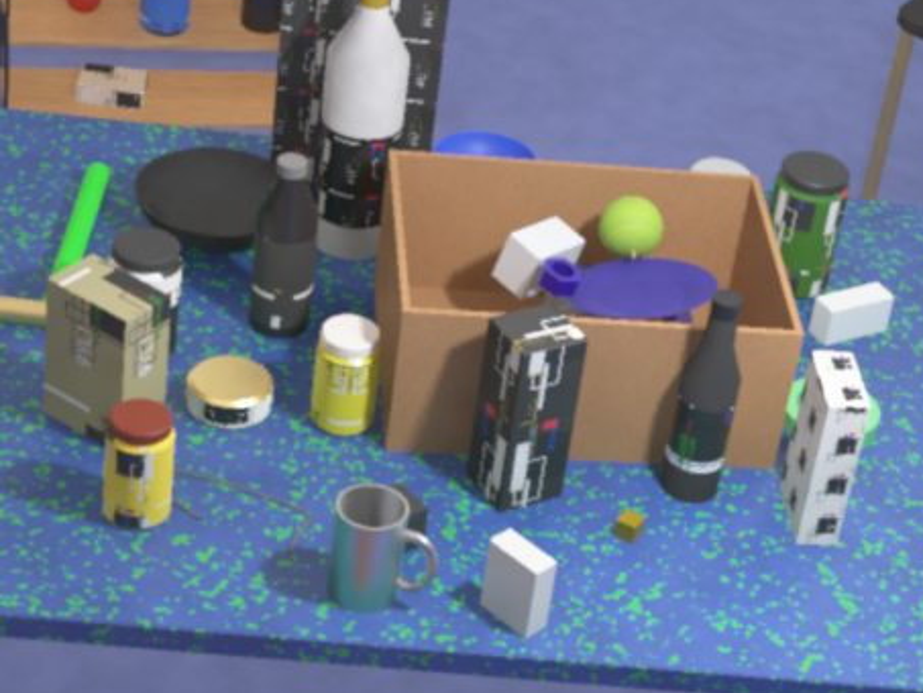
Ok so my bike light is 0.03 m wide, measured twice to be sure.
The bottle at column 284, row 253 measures 0.06 m across.
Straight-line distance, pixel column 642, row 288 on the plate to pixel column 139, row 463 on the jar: 0.59 m.
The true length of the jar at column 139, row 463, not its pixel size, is 0.12 m.
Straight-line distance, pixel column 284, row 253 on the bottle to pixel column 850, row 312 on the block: 0.63 m.
